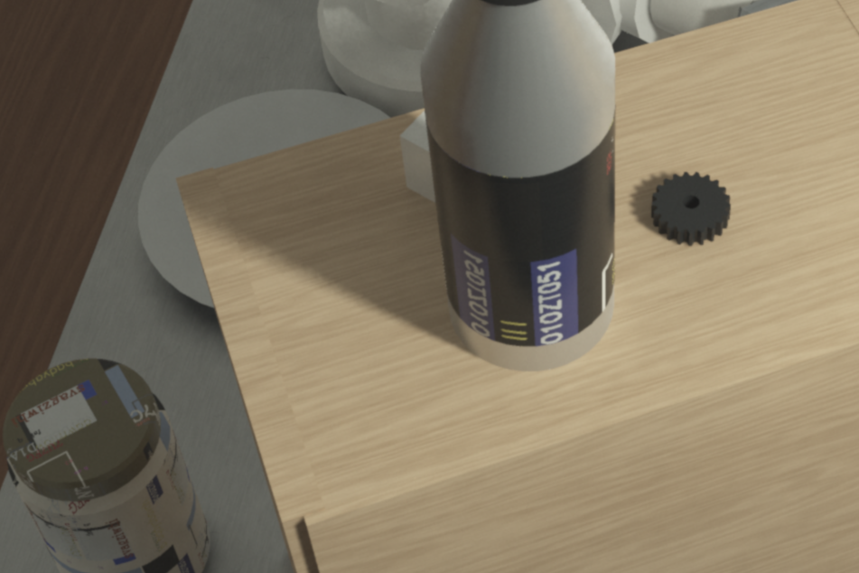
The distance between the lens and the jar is 773 mm.
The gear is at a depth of 633 mm.
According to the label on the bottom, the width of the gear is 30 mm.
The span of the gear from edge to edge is 30 mm.
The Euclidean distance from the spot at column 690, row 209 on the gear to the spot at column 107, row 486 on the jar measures 328 mm.
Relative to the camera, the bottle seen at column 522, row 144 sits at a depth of 553 mm.
